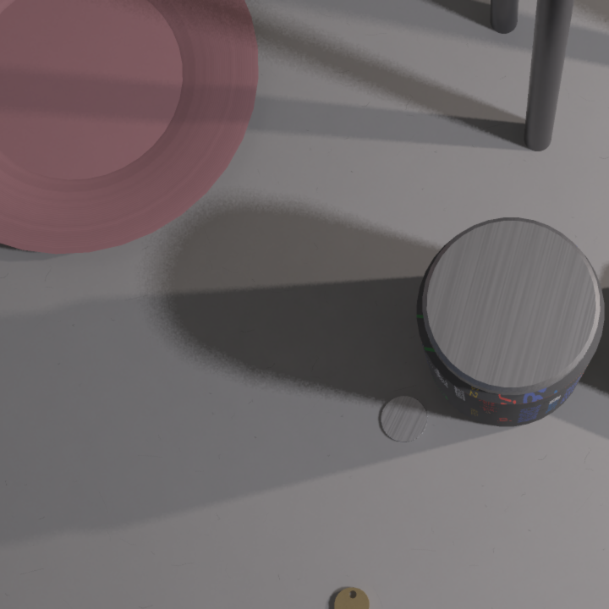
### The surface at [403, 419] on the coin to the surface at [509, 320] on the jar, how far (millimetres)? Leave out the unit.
157

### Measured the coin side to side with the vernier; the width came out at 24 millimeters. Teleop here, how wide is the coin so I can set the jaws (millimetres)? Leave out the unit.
24

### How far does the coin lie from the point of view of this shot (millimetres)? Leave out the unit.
772

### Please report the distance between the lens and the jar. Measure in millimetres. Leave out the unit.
638

